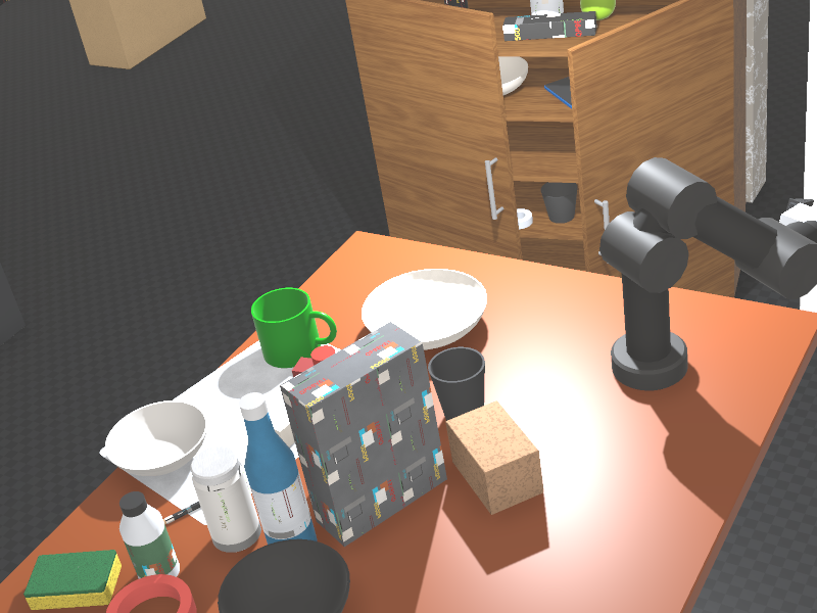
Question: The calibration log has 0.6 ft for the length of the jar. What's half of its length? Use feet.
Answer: 0.3

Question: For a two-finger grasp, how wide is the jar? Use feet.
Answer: 0.3

